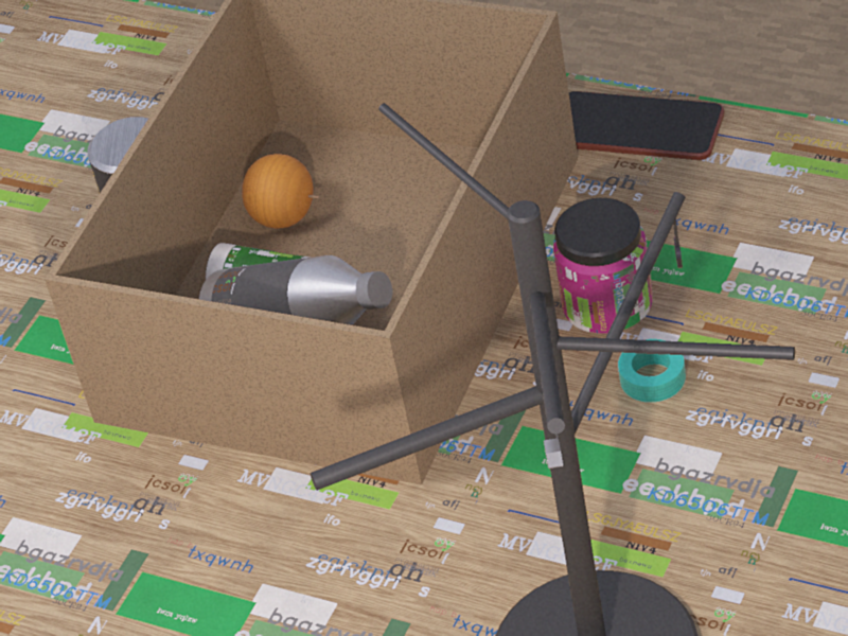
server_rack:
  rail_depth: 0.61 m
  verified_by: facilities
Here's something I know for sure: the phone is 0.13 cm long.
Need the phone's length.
Roughly 0.13 m. The 0.13 cm figure must have the wrong number or unit.
